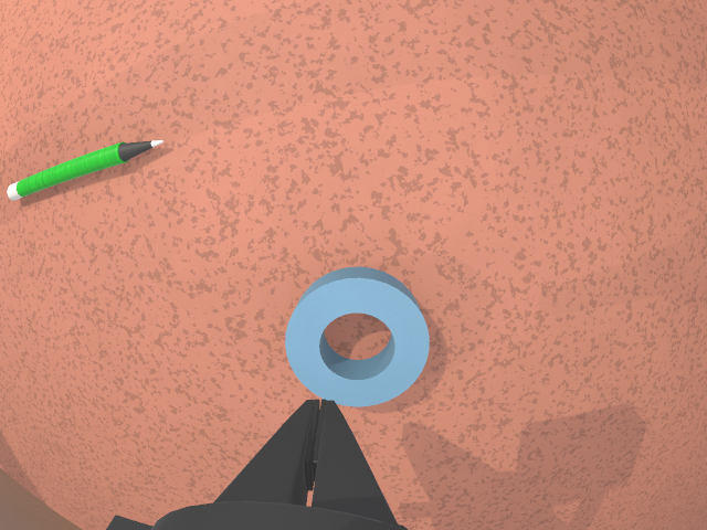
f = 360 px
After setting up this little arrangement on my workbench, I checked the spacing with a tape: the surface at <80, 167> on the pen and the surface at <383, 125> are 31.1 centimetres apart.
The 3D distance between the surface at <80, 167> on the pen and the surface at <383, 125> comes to 31.1 centimetres.
